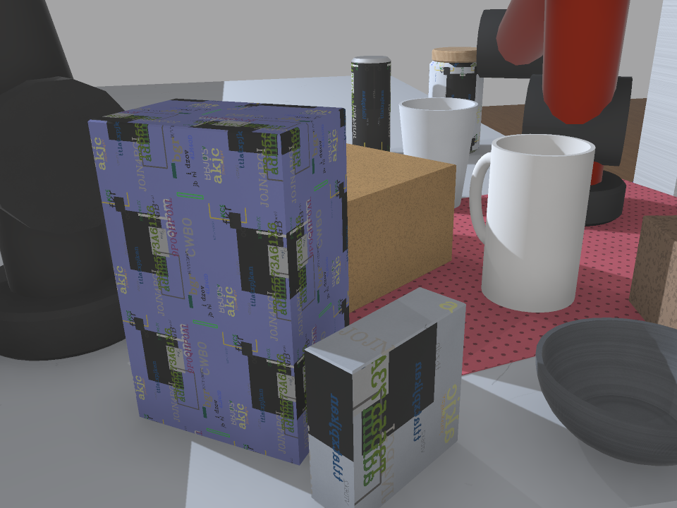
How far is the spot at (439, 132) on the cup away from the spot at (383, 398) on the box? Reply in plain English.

approx 16.1 inches

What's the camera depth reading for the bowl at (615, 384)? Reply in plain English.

Looks like 14.1 inches.

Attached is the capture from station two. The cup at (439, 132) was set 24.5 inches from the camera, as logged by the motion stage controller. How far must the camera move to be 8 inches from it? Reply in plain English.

It works out to 16.5 inches.

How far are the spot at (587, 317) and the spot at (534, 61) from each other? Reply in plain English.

Straight line: 16.9 inches.

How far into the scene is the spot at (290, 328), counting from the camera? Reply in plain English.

11.1 inches.

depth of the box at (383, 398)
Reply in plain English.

That's 10.4 inches.

